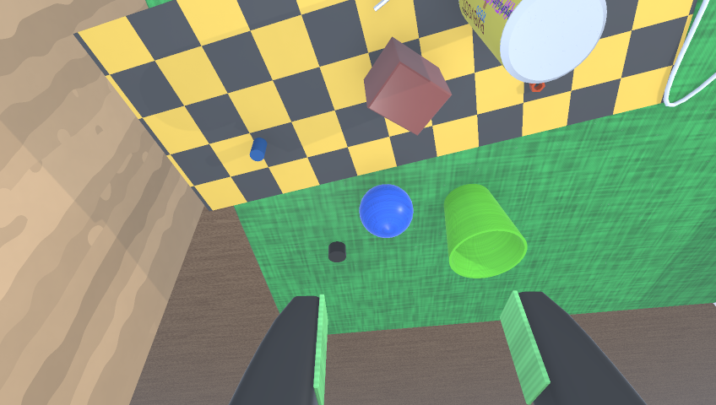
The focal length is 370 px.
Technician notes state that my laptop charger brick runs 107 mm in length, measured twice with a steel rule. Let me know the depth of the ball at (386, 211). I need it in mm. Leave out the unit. 429
